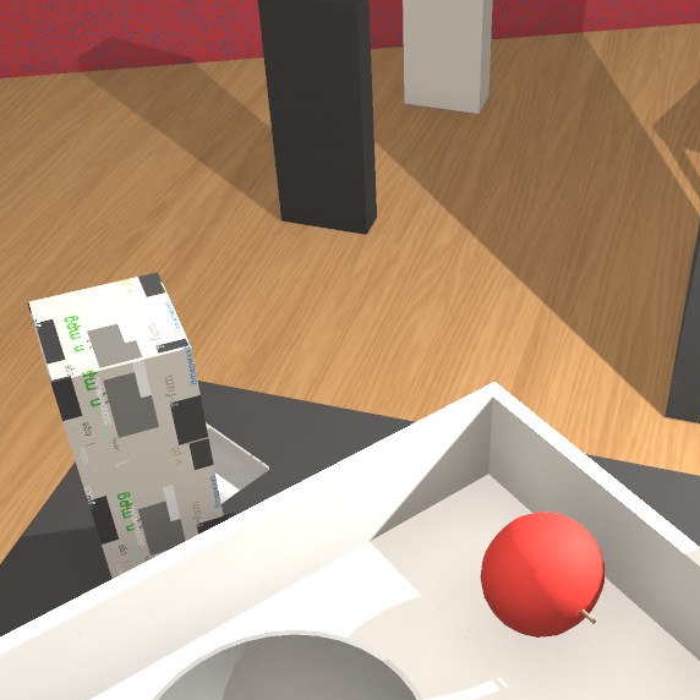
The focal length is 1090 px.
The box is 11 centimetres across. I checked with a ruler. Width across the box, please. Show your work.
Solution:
Actual size: about 11.0 cm (your figure)
So the width is 11.0 cm.
